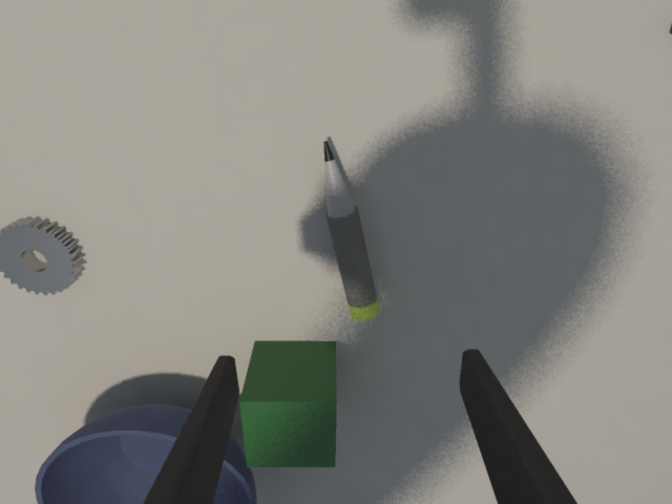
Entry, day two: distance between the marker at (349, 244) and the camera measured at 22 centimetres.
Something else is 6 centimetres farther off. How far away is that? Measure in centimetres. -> 28 centimetres
